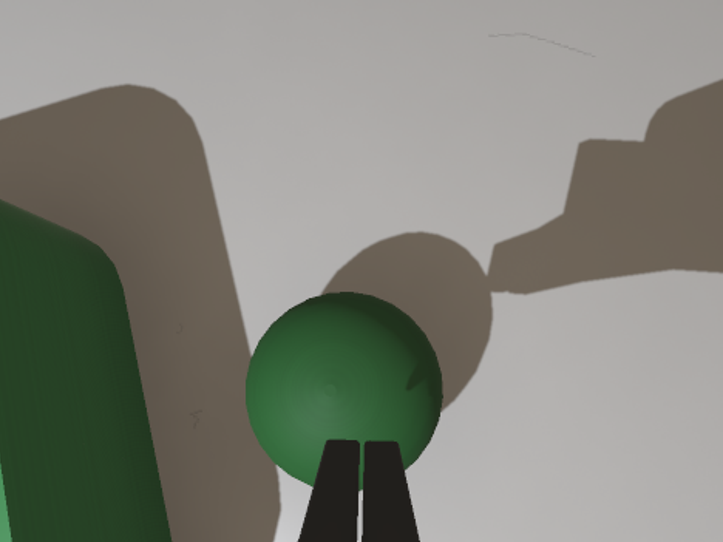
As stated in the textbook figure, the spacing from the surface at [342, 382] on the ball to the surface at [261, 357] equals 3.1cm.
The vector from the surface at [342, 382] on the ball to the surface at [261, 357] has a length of 3.1cm.
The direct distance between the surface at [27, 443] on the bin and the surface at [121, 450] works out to 5.1cm.
